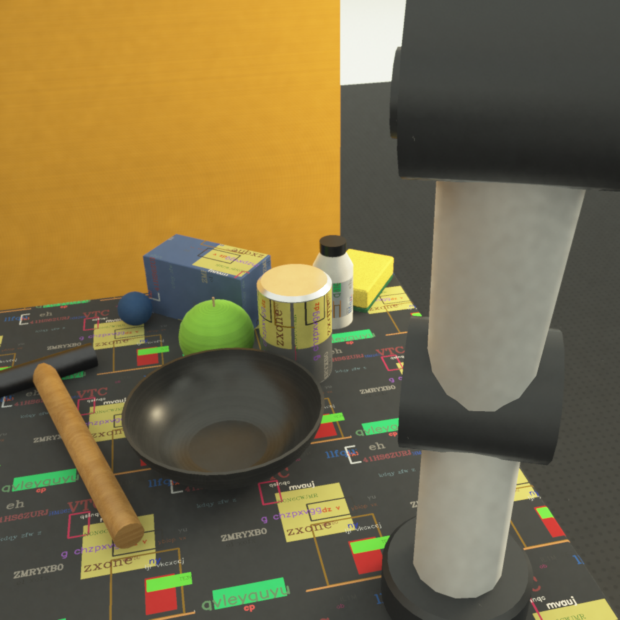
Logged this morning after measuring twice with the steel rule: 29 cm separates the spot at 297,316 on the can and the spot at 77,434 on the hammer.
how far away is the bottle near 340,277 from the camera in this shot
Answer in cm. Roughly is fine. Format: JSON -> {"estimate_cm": 106}
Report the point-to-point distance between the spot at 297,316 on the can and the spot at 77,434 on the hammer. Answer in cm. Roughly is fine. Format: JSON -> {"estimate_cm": 29}
